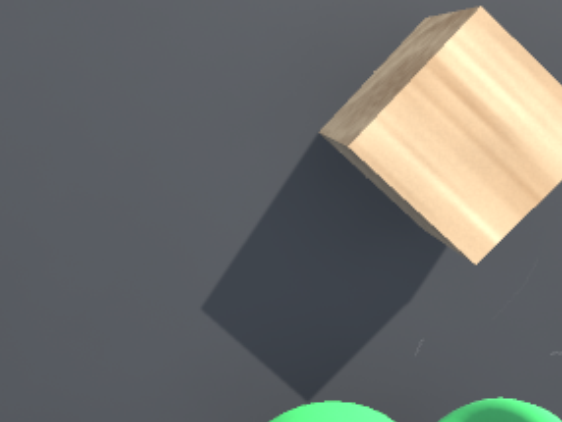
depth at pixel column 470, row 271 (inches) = 10
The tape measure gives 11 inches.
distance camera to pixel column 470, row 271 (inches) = 11
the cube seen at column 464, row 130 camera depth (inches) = 9
